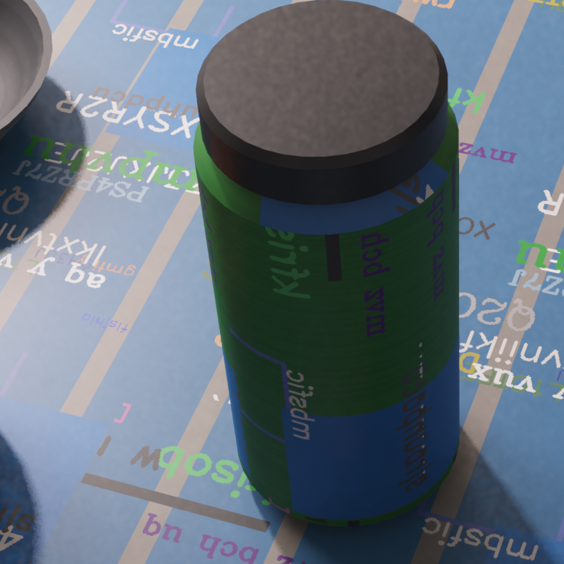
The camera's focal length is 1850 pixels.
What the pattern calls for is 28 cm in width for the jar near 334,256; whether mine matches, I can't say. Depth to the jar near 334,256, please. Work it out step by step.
Physical span ≈ 6.1 cm
Opposite edges: (210, 263), (459, 262)
Span in the image = sqrt((459 - 210)^2 + (263 - 262)^2) = 249 px
Depth = focal length * physical span / span in the image = 1850 * 6.1 / 249 = 45.3 cm
